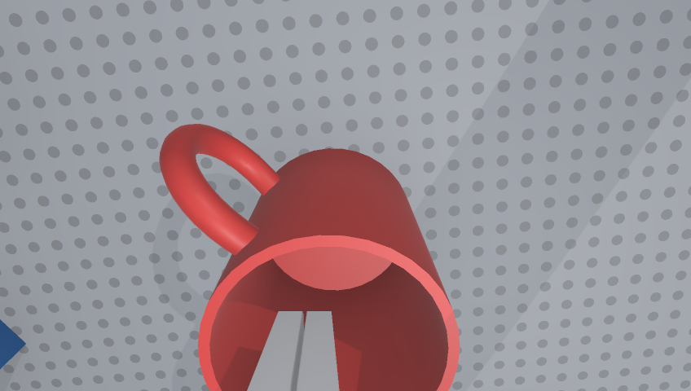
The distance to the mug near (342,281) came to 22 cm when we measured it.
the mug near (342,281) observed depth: 22 cm.
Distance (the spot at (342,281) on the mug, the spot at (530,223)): 8.9 cm.
